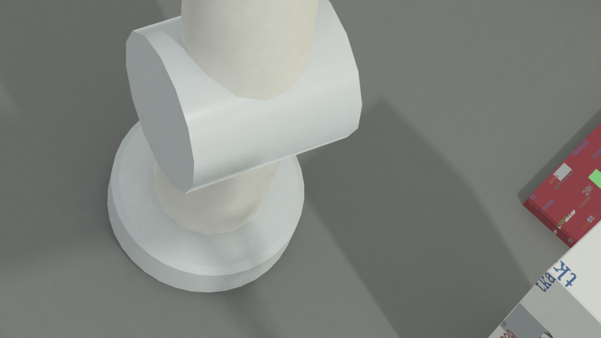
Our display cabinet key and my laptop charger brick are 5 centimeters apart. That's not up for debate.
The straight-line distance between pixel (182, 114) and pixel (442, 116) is 28 centimeters.
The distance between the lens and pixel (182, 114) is 80 centimeters.
